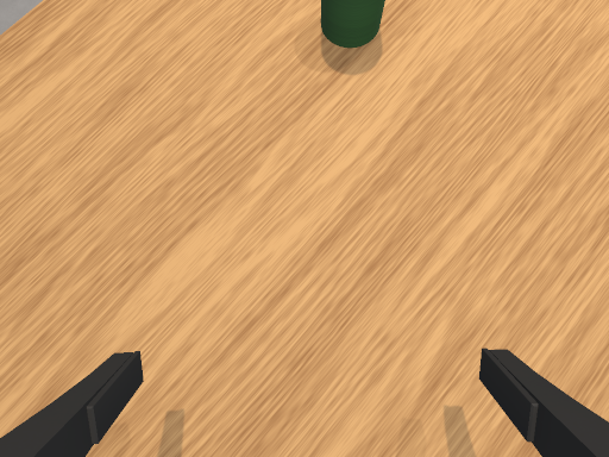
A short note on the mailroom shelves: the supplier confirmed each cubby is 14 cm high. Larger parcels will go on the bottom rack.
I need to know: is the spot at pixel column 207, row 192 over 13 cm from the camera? Yes.
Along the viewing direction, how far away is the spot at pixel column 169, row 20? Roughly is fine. About 21 cm from the camera.
